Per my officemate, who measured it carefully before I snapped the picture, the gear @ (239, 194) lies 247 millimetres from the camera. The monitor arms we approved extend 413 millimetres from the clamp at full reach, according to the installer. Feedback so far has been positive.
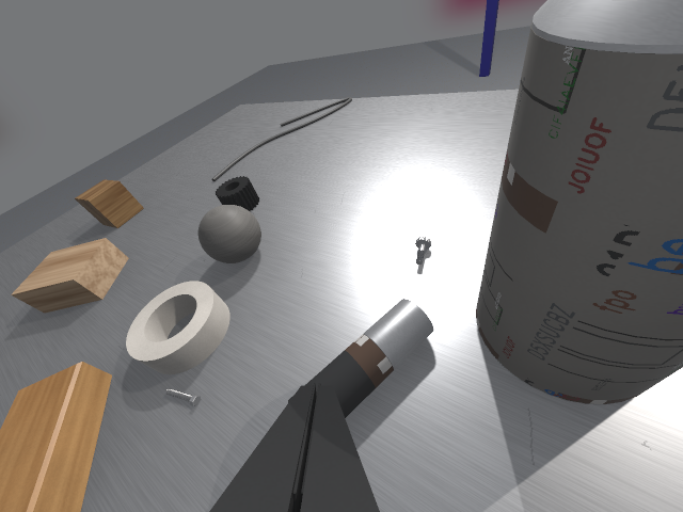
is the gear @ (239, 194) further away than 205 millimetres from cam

yep

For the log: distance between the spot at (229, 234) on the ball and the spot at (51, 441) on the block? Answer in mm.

approx. 126 millimetres

